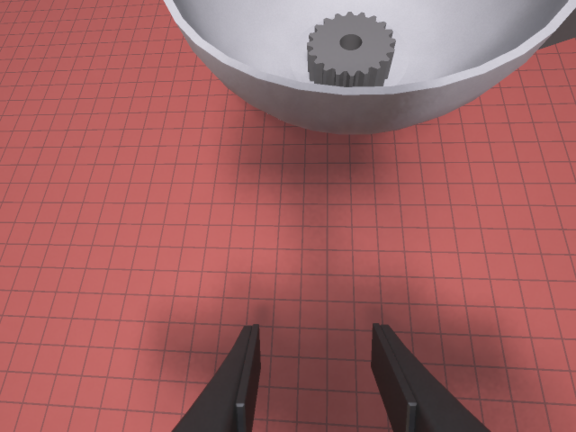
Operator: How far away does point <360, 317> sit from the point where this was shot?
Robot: 13.7 centimeters or so.
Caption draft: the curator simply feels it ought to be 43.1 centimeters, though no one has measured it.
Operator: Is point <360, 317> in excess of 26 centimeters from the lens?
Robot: No.
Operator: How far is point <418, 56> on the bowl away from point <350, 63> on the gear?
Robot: The distance is about 4.6 centimeters.
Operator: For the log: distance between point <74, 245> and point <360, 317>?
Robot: Just about 13.7 centimeters.
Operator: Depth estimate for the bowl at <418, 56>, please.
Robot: About 18 centimeters from the camera.
